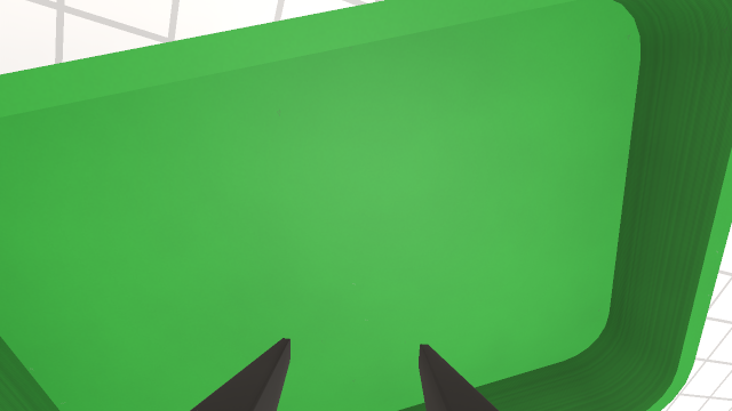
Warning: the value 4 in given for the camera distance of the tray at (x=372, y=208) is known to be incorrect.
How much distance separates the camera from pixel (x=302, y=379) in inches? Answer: around 6 in
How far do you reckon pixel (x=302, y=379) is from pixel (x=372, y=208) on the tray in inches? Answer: around 3 in
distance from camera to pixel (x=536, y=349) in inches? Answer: around 7 in
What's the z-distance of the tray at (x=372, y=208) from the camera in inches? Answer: around 5 in
